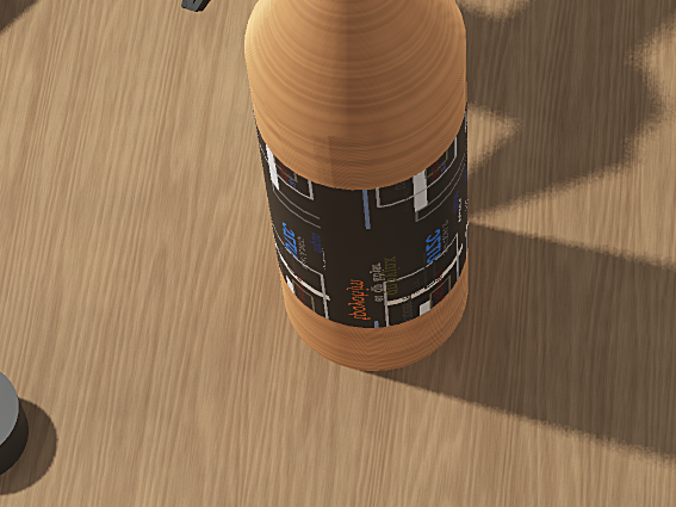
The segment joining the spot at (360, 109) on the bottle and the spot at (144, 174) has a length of 238 mm.
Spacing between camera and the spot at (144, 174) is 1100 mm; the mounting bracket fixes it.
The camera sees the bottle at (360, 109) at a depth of 860 mm.
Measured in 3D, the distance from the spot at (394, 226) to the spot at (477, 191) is 162 mm.
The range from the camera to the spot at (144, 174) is 1100 mm.
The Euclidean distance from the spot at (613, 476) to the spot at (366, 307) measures 132 mm.
